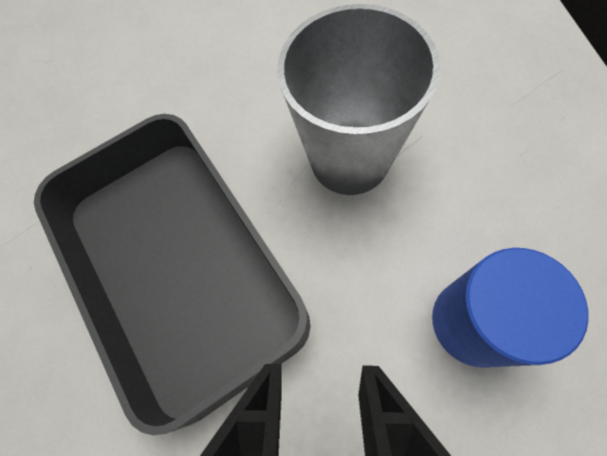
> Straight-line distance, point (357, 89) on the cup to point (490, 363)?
about 0.16m
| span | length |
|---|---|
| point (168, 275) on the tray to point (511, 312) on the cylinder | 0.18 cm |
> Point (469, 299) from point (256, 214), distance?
about 0.14m
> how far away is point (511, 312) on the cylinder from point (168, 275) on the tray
0.18 cm can't be right. It looks like about 0.18m.
